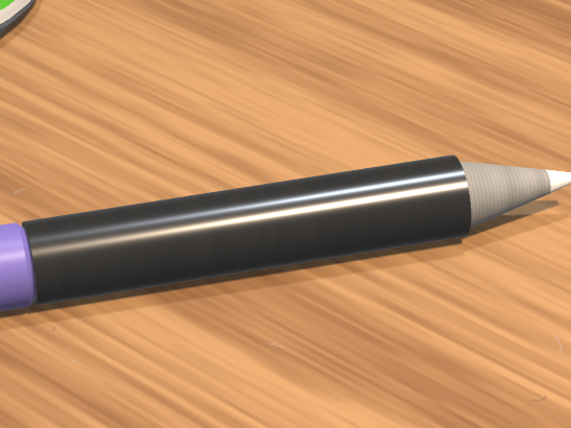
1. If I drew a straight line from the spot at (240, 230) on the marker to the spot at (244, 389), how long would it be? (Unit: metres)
0.028
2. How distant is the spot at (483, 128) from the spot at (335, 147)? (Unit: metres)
0.024
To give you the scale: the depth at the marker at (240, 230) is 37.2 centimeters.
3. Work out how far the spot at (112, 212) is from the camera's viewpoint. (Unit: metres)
0.372
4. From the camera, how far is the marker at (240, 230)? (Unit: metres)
0.372
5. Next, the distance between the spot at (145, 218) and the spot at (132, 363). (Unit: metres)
0.023
